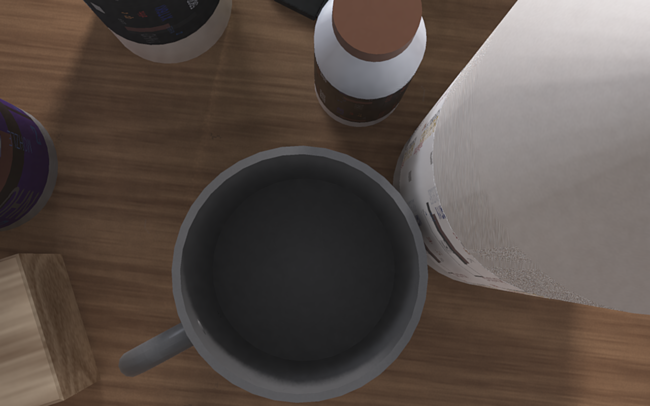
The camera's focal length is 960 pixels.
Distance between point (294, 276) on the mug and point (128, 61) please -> Roughly 12.9 cm.
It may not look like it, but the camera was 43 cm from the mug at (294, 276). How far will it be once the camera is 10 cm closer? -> 33 cm.
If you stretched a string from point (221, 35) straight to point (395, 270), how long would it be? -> Roughly 13.3 cm.
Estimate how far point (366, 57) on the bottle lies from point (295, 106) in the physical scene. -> Roughly 12.6 cm.
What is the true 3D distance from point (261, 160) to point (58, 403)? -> Roughly 17.5 cm.
